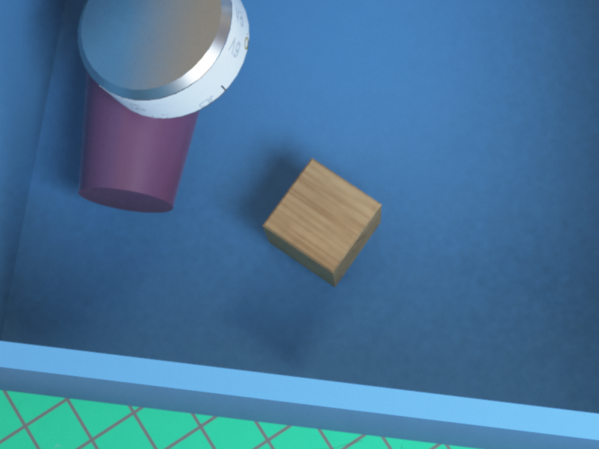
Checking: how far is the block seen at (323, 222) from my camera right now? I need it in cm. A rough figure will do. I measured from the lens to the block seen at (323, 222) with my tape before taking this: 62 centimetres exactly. 62
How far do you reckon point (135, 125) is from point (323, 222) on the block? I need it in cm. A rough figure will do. 11
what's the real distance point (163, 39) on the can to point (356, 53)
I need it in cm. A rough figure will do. 16
